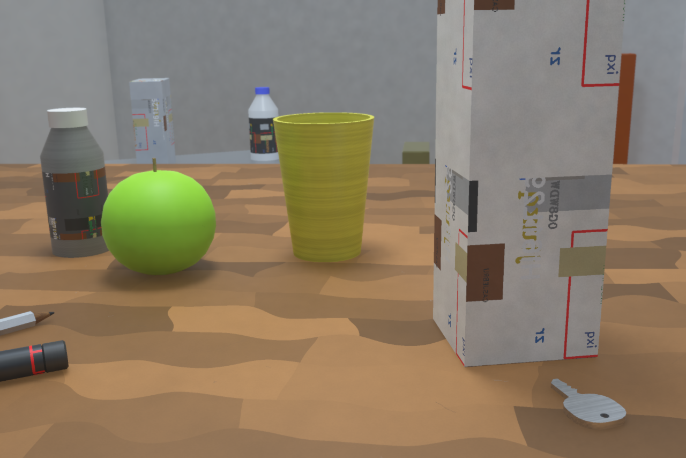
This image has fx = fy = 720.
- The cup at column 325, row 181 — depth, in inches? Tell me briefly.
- Looks like 21.4 inches.
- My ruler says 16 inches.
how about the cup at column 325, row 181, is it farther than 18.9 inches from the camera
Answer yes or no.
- No
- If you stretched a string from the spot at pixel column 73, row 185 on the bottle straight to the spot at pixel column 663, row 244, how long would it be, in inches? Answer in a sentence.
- I get 14.2 inches.
